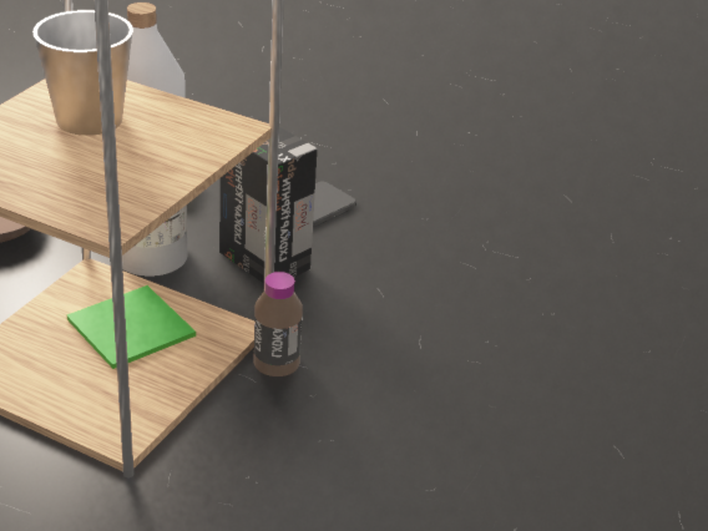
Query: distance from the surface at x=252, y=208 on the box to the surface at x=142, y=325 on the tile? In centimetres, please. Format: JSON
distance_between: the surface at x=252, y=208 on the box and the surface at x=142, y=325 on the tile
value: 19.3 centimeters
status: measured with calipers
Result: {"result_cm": 19.3}
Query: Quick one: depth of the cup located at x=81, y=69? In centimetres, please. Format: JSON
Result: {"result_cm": 115.9}
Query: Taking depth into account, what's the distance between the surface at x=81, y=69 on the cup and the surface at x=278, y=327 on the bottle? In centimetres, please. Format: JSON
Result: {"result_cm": 34}
